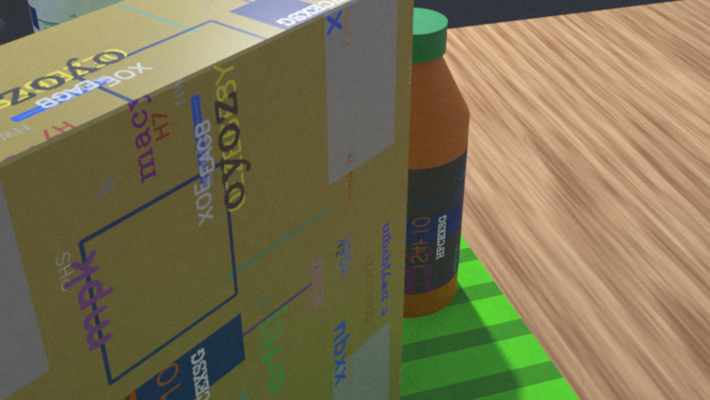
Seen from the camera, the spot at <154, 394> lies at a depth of 24.7 centimetres.
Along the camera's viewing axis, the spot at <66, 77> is 21.5 centimetres out.
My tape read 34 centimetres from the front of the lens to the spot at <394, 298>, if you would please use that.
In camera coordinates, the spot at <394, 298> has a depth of 34 centimetres.
